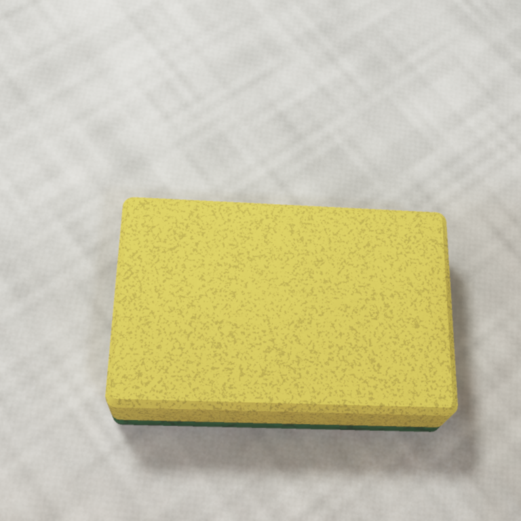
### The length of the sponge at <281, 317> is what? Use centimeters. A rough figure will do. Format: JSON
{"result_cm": 10}

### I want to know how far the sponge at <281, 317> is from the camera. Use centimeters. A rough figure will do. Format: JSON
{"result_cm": 28}

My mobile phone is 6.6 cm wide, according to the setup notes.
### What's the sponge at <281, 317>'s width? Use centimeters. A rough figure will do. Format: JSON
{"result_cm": 7}

